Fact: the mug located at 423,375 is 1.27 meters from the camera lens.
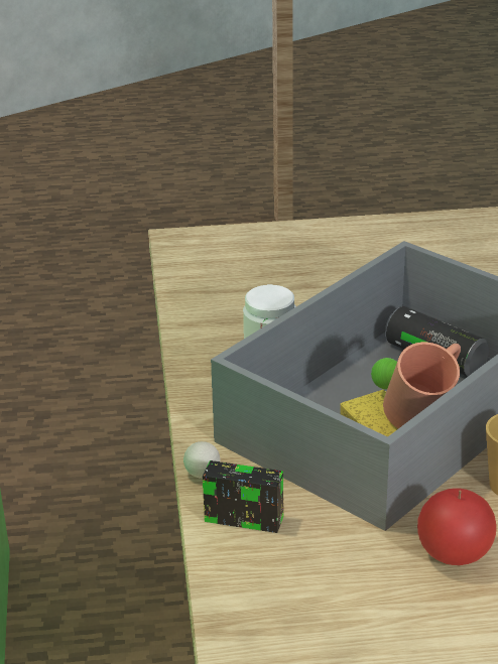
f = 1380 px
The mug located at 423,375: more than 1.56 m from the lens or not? no
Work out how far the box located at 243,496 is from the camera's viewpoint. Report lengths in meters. 1.16
